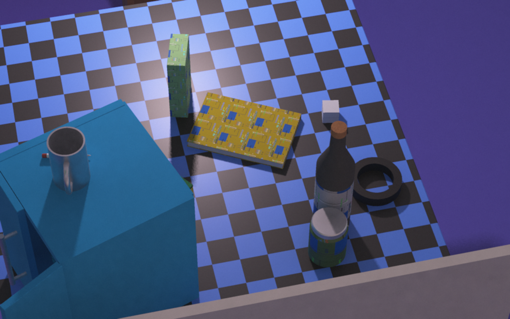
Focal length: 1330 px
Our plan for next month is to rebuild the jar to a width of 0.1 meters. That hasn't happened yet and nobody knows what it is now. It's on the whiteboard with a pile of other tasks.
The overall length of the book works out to 0.21 meters.
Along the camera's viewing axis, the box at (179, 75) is 2.79 meters out.
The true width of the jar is 0.07 meters.
